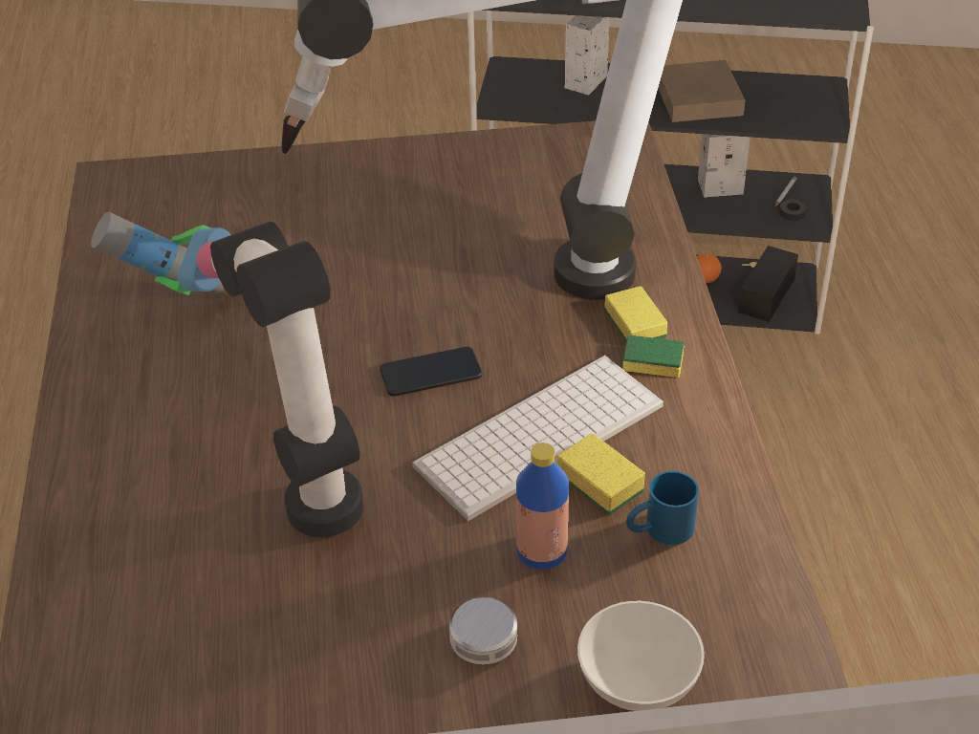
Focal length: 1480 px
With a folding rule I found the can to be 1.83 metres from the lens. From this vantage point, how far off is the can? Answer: 1.83 metres
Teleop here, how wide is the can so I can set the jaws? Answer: Around 0.08 metres
